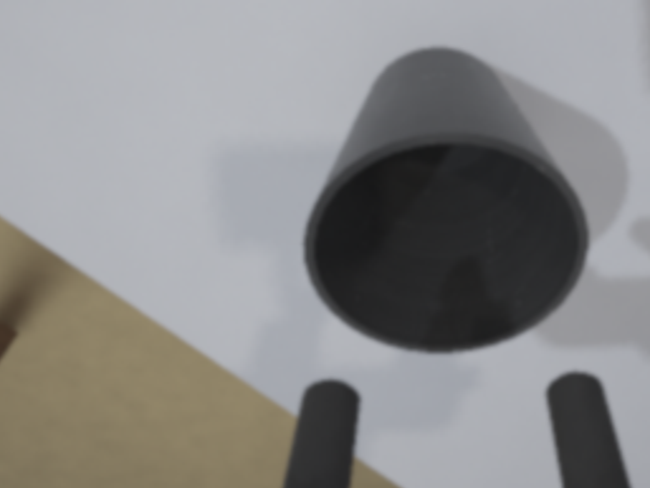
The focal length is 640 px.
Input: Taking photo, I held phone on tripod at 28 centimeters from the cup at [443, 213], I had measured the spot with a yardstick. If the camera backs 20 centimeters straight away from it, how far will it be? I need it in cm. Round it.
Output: 48 centimeters.
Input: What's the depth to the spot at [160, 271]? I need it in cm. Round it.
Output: Approximately 36 centimeters.
